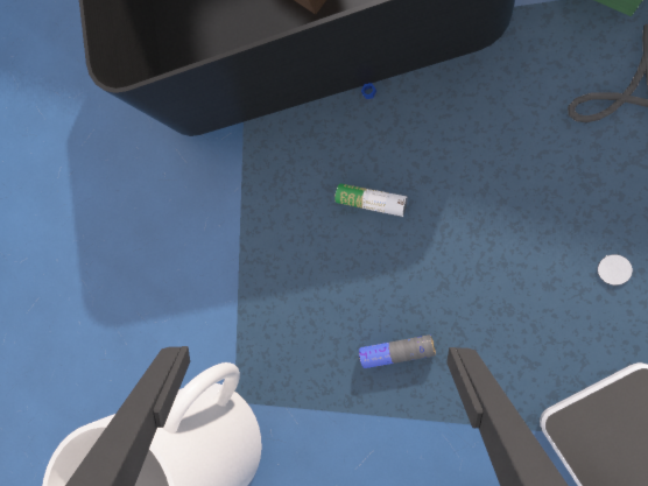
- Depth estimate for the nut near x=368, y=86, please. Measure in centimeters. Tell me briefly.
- Around 33.7 cm.
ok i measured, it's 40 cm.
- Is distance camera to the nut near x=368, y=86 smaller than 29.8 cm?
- no
